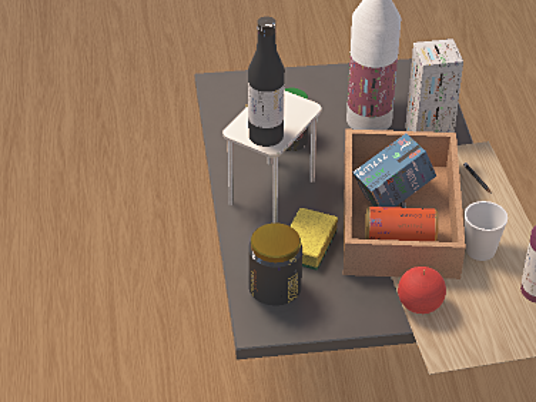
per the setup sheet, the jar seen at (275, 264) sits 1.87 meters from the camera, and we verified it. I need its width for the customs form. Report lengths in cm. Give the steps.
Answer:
Depth = 187.0 cm, as given
Edge pixels: (248, 264), (301, 264)
Apparent size = 301 − 248 = 53 px
Focal length ≈ 1380 px
Physical size = depth × apparent size ÷ focal length = 187.0 × 53 ÷ 1380 = 7.2 cm
